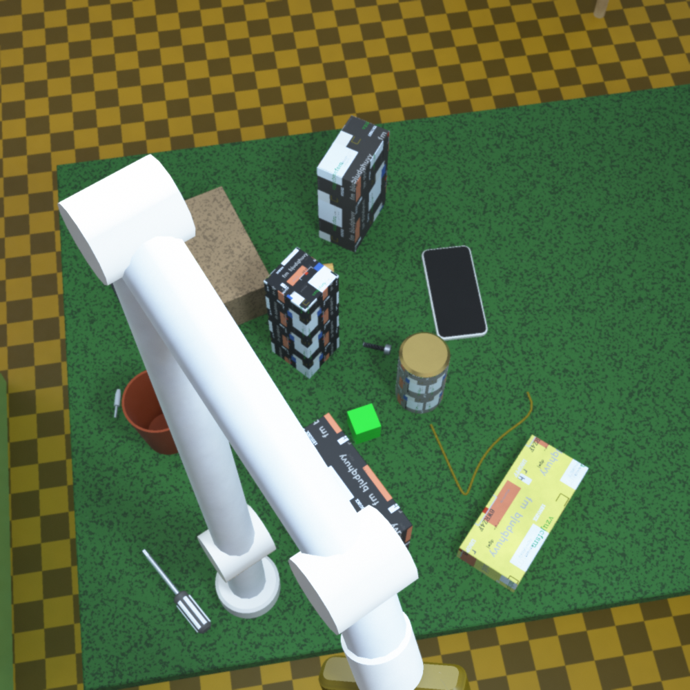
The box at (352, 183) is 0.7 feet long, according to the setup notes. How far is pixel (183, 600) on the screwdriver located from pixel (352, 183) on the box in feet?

2

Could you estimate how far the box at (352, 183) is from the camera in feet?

5.1

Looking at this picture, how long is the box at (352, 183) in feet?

0.7

